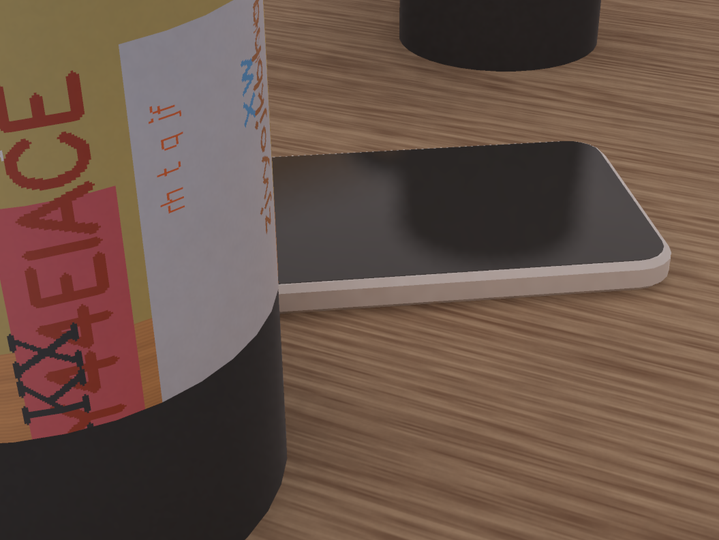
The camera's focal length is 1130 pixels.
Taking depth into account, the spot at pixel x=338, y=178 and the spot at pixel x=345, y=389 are 3.4 in apart.
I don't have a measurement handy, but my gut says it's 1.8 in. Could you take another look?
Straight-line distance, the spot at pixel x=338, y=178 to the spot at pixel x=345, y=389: 3.4 in.
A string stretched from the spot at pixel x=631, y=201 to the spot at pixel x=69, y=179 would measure 7.4 in.
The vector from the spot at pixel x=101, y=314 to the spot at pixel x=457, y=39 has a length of 10.6 in.
